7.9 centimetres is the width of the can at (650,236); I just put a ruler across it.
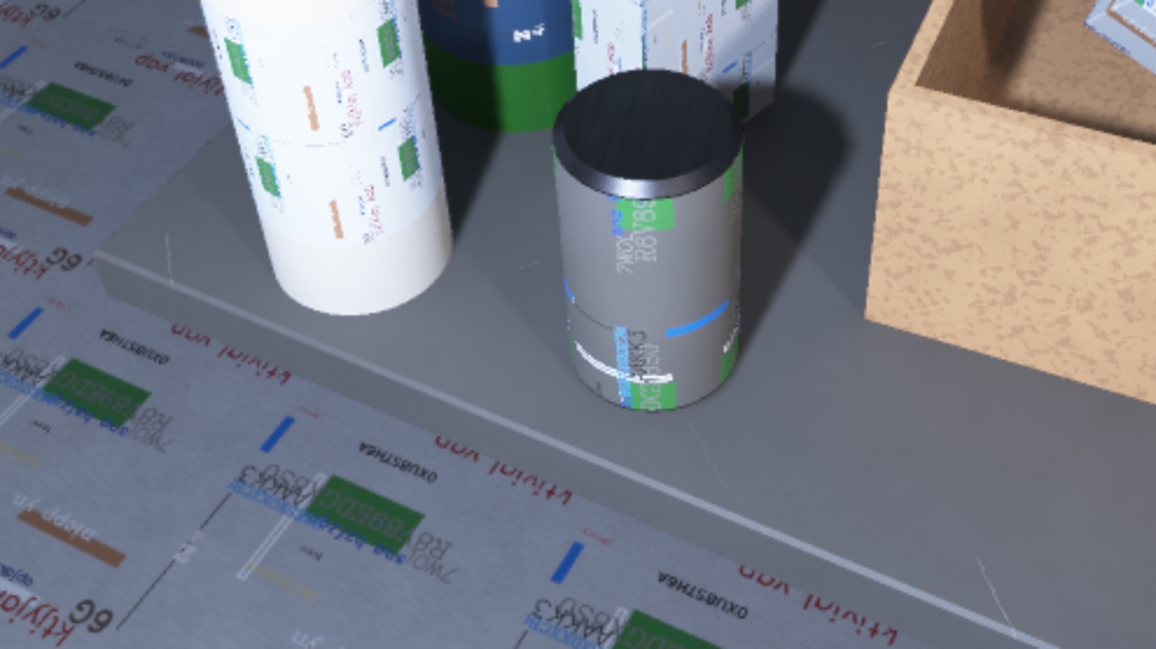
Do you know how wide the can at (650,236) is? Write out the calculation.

True size = 7.9 cm (your figure)
There's nothing to calculate: the width is 7.9 cm.
